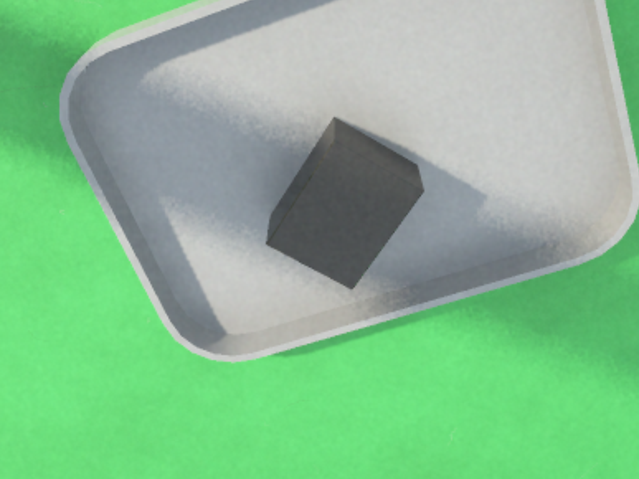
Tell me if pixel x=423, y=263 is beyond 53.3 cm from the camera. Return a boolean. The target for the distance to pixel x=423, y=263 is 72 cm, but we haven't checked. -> False
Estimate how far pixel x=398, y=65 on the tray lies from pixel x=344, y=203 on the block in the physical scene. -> Approx. 5.4 cm
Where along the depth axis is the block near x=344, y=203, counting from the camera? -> Approx. 29 cm
